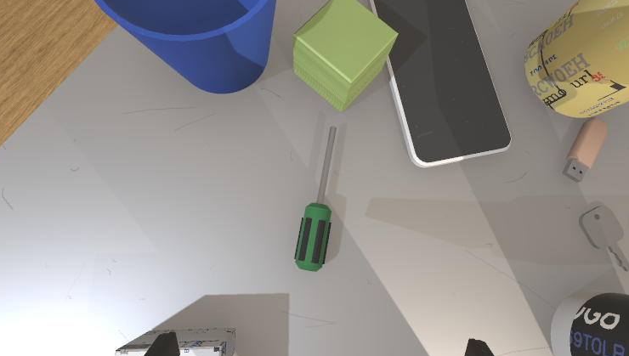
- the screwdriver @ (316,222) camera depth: 190 mm
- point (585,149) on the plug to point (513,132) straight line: 48 mm
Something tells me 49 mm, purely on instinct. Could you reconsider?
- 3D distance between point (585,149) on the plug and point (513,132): 48 mm
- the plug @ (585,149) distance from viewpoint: 218 mm
